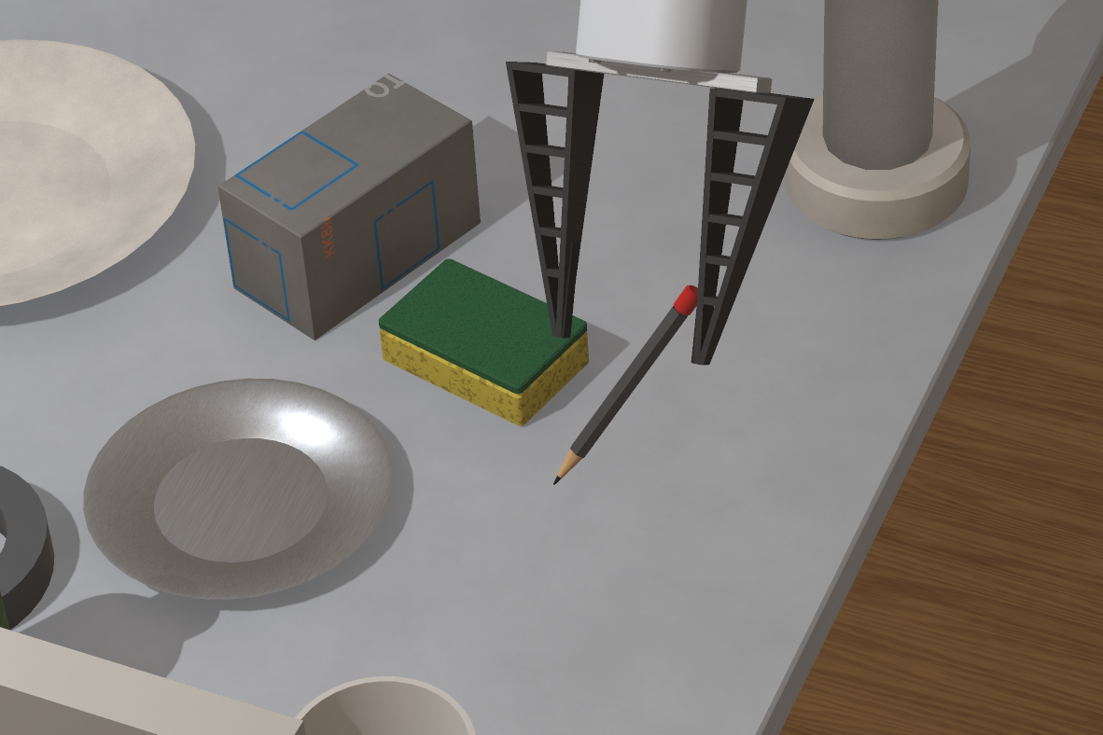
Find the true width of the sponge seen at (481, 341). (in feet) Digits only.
0.2

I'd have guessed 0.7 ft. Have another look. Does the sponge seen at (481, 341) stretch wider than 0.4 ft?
no

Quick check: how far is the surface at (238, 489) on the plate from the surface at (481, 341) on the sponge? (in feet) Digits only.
0.5

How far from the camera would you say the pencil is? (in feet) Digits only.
4.2

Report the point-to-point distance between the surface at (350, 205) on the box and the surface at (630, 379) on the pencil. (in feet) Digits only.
1.5

